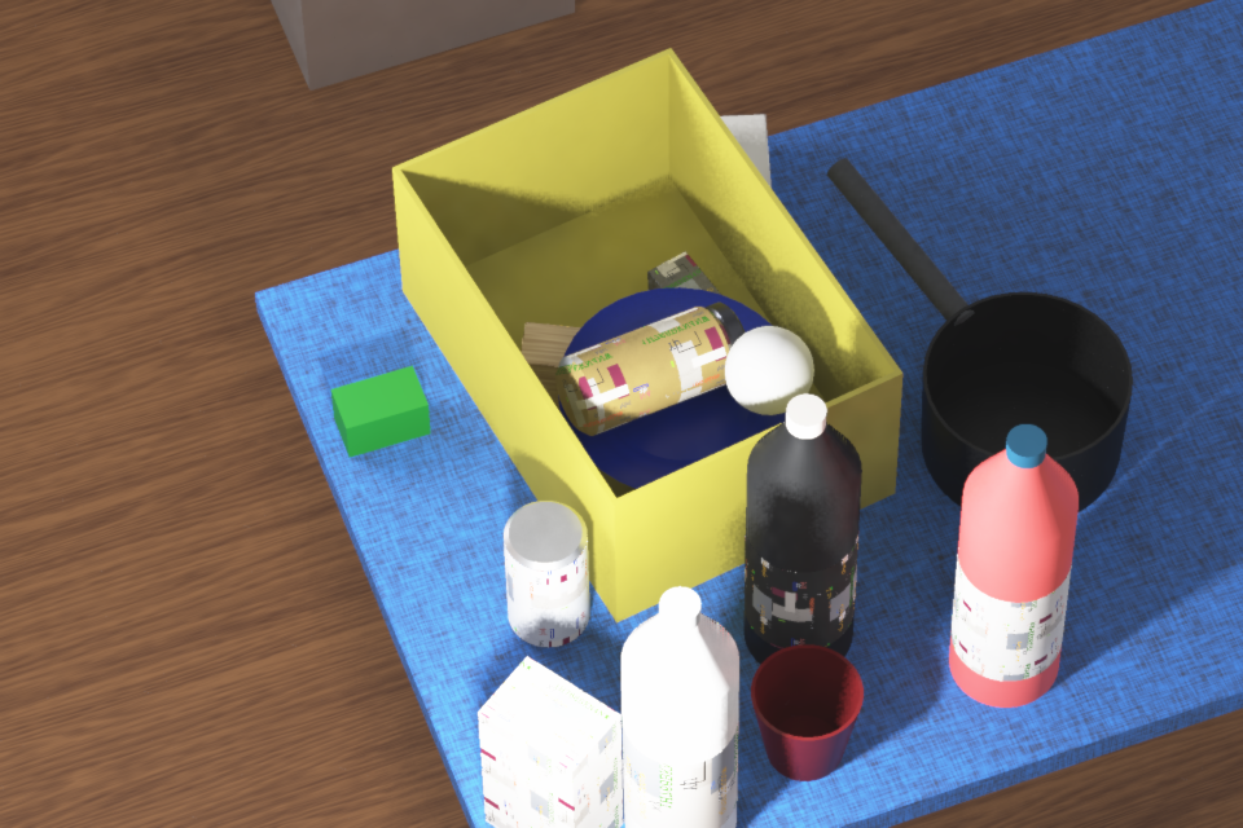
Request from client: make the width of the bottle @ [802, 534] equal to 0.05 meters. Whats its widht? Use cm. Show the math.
Depth ≈ 363.4 cm
Endpoints: (746, 528), (858, 531)
Size in the image = √((858 − 746)² + (531 − 528)²) = 112 px
Focal length ≈ 4720 px
Physical size = depth × size in the image / focal length = 363.4 × 112 / 4720 = 8.6 cm
